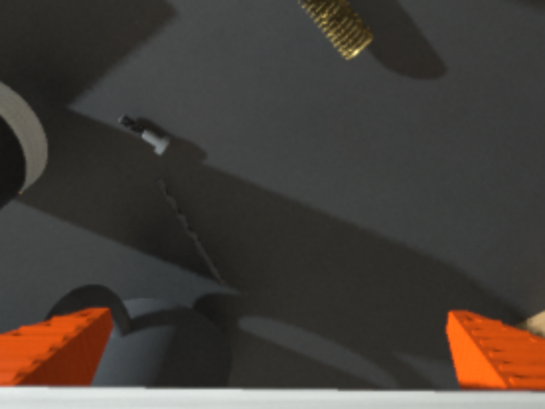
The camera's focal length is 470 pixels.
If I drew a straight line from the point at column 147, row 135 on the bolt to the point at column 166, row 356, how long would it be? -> Roughly 0.092m.
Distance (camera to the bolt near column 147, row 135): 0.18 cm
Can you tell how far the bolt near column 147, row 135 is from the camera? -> I think there's been a mix-up: it looks like 0.18m, not 0.18 cm.
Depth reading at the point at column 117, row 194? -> Its depth is about 0.201m.
